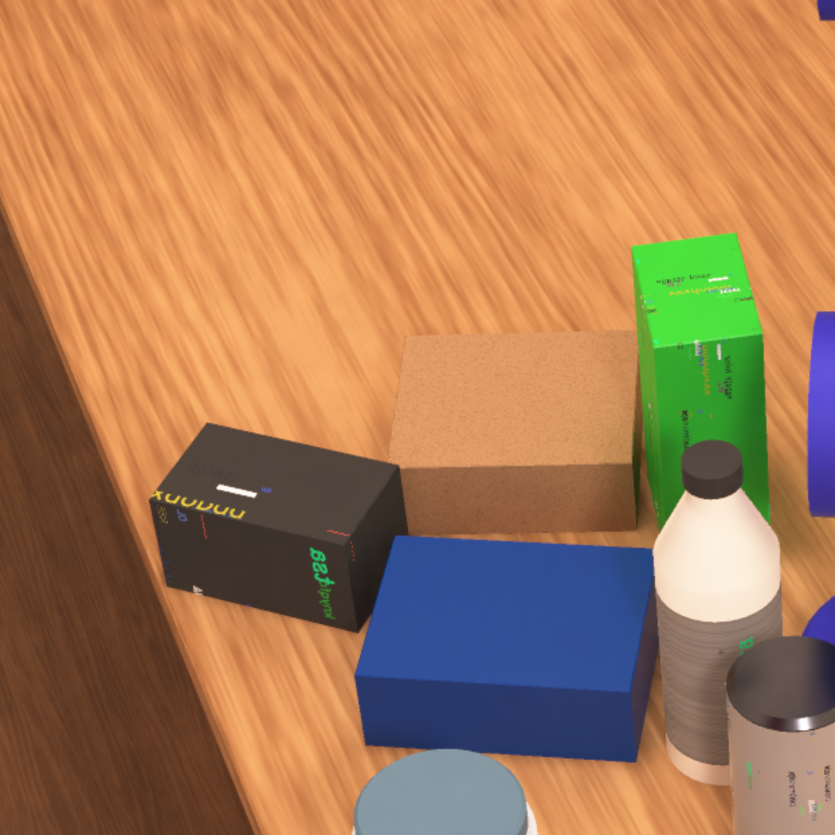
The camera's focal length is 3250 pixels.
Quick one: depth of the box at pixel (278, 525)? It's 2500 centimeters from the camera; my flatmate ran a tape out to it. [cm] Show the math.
2500 centimeters can't be right, so I'll go by the picture.
Physical size ≈ 9.5 cm
Edge pixels: (257, 607), (297, 443)
Apparent size = sqrt((297 - 257)^2 + (607 - 443)^2) = 169 px
Depth = focal length * physical size / apparent size = 3250 * 9.5 / 169 = 182.7 cm
